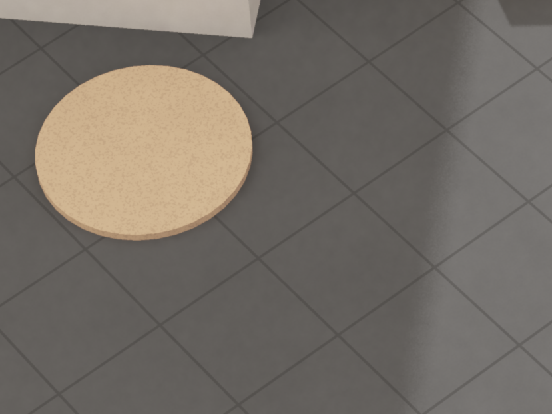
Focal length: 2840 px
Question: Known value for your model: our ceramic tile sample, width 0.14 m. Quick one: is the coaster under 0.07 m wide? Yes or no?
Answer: No.

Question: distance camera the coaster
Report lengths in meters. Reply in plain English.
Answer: The coaster has a depth from the camera of 1.27 m.

